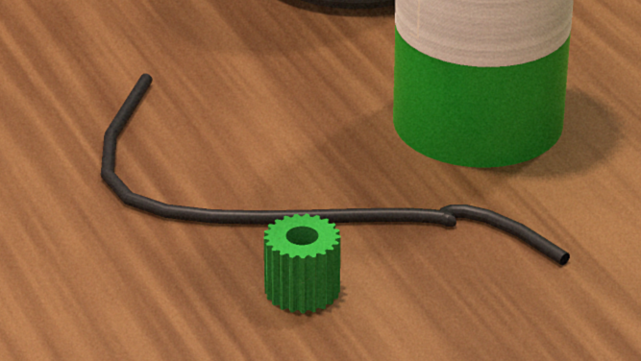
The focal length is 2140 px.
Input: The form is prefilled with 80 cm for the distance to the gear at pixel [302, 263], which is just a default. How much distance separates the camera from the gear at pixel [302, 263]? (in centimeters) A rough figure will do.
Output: around 65 cm
